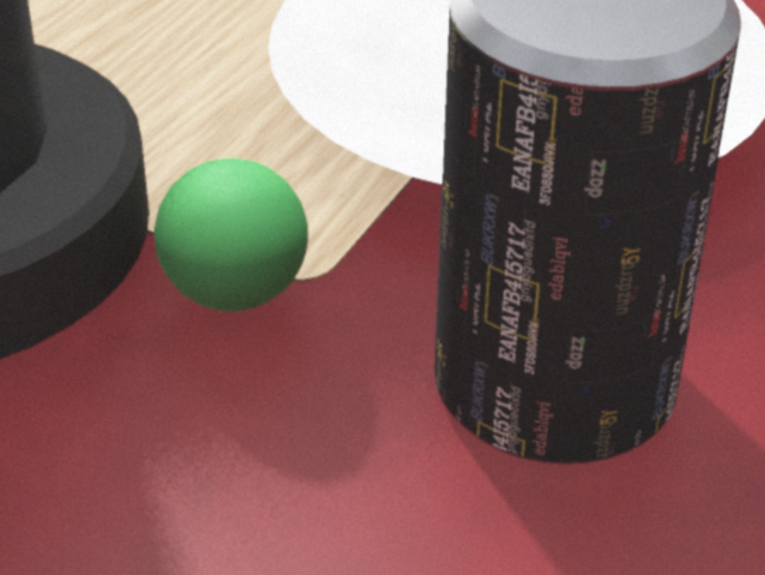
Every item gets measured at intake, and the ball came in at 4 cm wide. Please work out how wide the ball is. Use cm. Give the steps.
Actual size = 4.0 cm (your figure)
No estimate is needed, so the answer is 4.0 cm.
